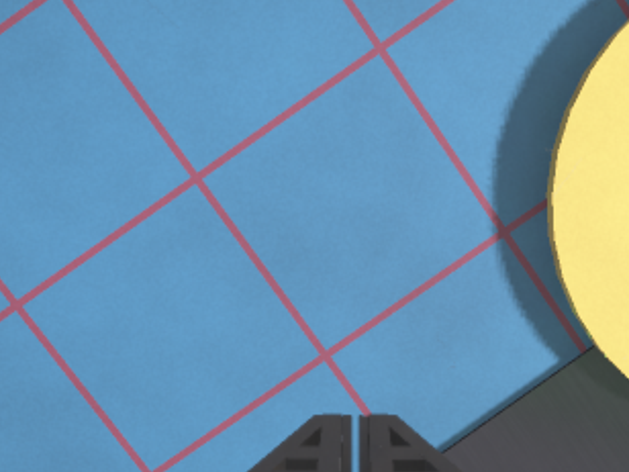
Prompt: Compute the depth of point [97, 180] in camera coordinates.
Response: approximately 0.151 meters

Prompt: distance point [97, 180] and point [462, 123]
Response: approximately 0.075 meters

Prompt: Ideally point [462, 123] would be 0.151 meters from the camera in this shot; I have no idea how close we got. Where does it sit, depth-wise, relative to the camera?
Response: approximately 0.148 meters

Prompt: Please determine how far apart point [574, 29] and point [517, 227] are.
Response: approximately 0.042 meters

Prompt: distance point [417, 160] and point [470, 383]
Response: approximately 0.049 meters

